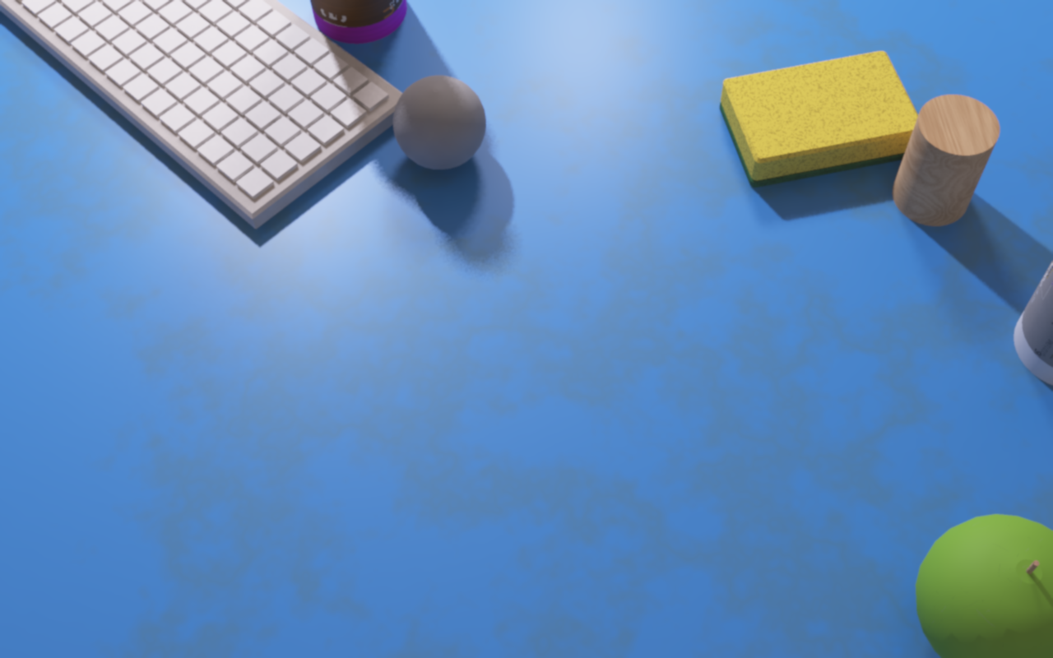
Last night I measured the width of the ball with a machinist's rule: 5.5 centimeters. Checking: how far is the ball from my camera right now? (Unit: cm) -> 73.4
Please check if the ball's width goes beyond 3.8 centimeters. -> yes
